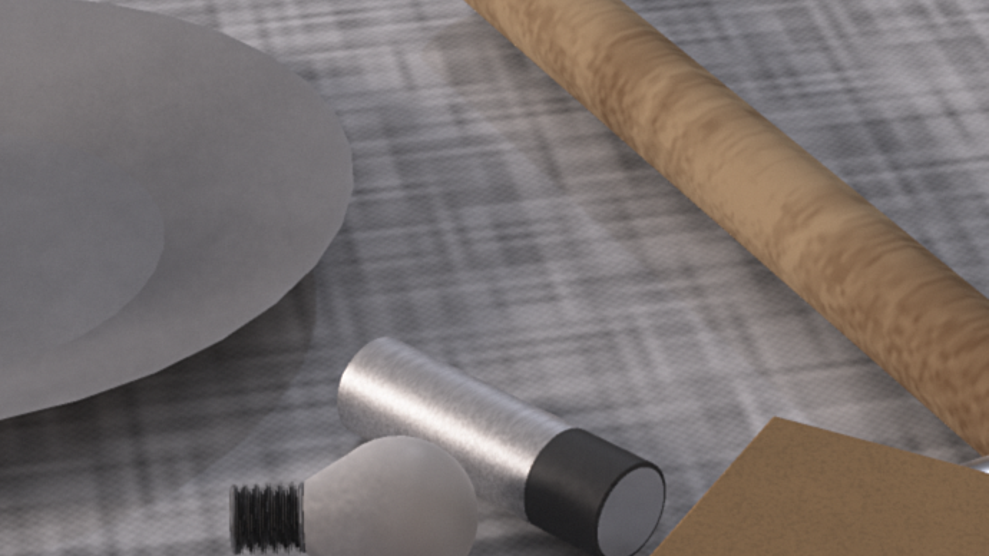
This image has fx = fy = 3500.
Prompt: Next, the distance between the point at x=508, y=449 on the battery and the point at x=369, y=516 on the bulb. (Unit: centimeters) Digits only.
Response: 3.9

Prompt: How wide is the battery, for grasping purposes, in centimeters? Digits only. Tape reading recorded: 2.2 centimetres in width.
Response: 2.2

